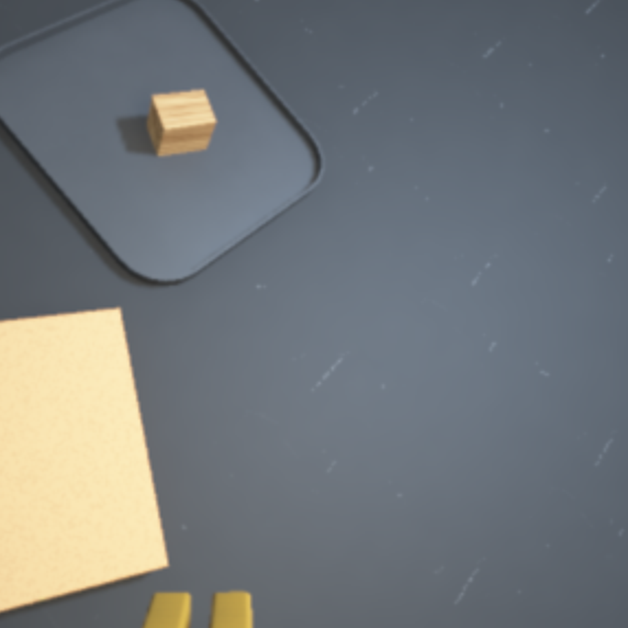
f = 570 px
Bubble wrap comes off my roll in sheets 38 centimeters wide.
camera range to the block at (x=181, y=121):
42 centimeters
